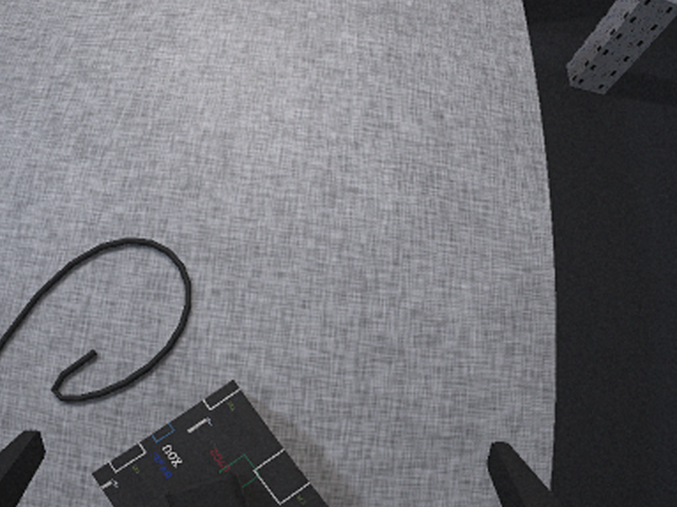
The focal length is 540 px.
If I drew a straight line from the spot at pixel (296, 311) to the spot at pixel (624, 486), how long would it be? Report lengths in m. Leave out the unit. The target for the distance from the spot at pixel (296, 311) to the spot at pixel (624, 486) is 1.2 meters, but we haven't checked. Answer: 1.321
